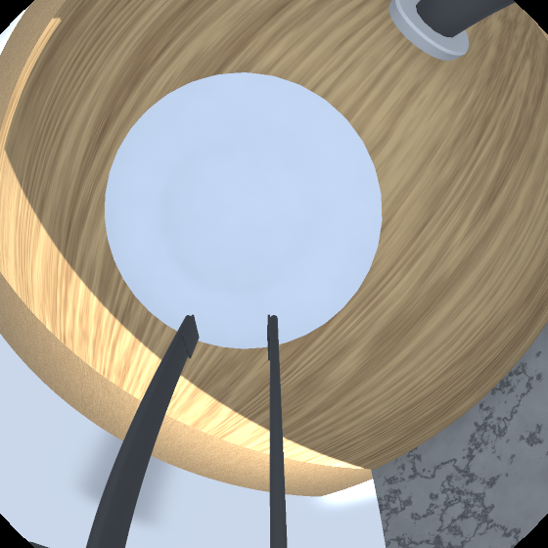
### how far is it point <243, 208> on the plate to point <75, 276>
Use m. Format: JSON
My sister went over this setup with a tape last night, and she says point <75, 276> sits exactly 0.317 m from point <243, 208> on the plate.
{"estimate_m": 0.317}

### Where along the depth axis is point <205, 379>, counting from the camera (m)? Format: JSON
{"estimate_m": 0.351}

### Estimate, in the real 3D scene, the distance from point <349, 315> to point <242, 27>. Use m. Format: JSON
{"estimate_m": 0.396}

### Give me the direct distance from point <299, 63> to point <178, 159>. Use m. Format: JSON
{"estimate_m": 0.174}

